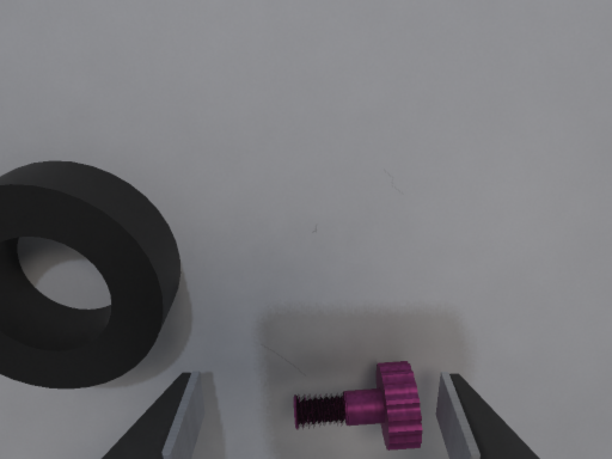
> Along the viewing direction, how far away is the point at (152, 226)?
11.8 centimetres
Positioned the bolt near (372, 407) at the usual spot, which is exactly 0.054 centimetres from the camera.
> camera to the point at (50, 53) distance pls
10.9 centimetres
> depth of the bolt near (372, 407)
It looks closer to 13.3 centimetres, so I'd double-check that 0.054 centimetres.
